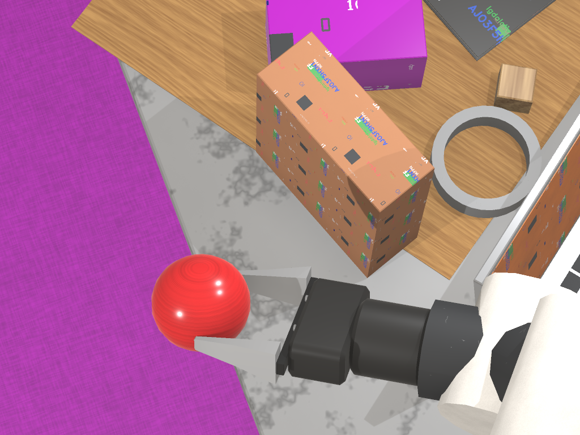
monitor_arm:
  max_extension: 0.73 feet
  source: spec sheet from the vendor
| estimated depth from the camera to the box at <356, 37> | 6.3 feet |
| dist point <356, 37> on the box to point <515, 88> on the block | 0.5 feet |
